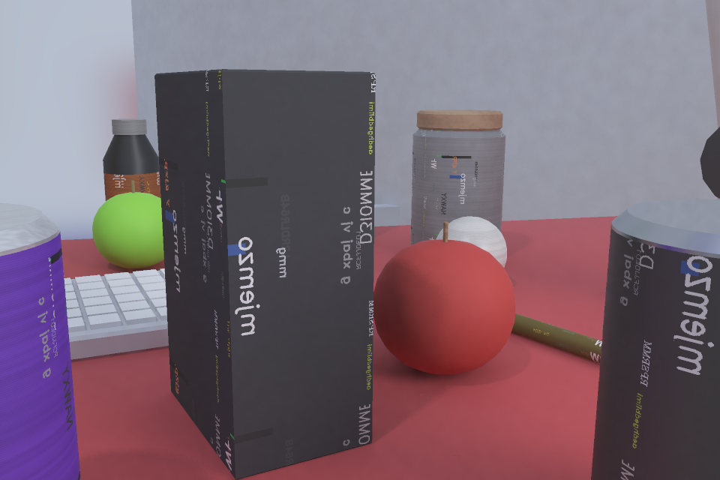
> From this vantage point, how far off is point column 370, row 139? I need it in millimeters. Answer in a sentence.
It's 269 millimetres away.
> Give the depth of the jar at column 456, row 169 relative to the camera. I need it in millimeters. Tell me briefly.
570 millimetres.
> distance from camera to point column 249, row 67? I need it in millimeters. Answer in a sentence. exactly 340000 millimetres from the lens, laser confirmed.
I think there's been a mix-up: it looks like 4214 millimetres, not 340000 millimetres.
